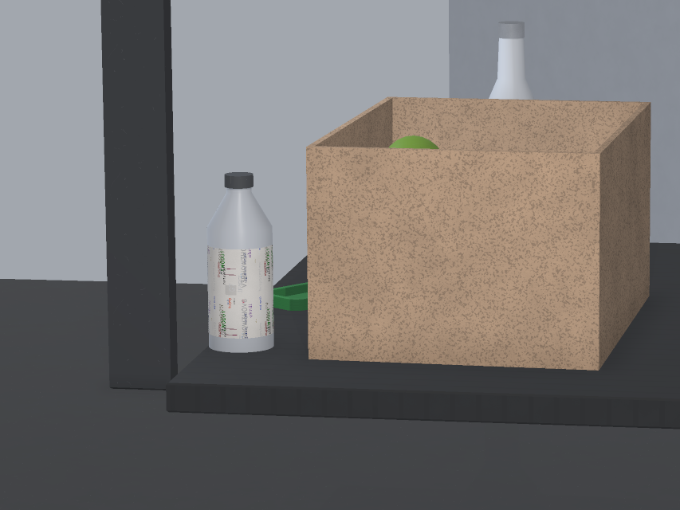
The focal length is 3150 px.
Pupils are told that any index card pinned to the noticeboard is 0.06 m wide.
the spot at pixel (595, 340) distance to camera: 3.2 m
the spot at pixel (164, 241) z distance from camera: 6.9 m
